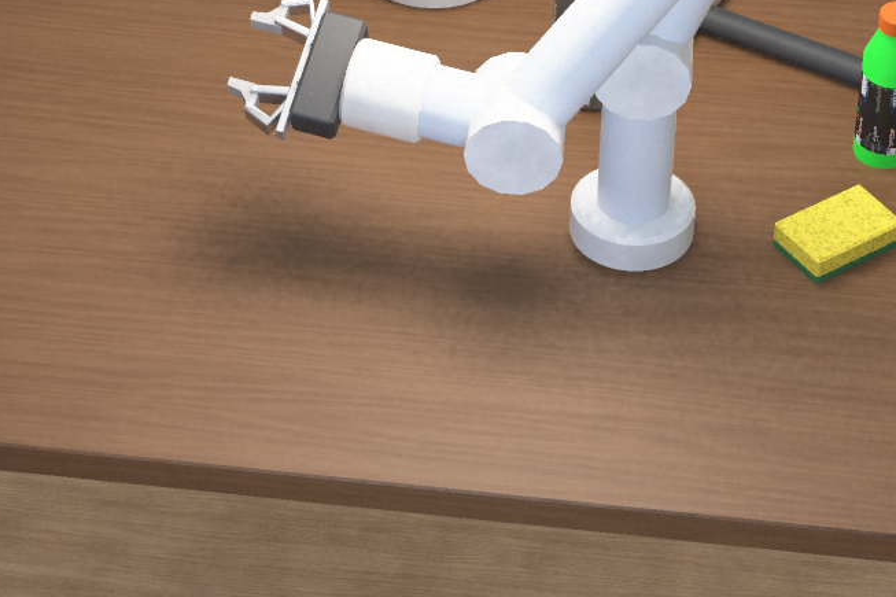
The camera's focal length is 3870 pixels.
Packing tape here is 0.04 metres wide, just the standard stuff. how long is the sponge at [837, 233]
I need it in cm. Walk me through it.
Distance ≈ 305.6 cm
Opposite edges: (787, 257), (887, 210)
Apparent size = sqrt((887 - 787)^2 + (257 - 210)^2) = 110 px
Actual size = distance * apparent size / focal length = 305.6 * 110 / 3870 = 8.7 cm
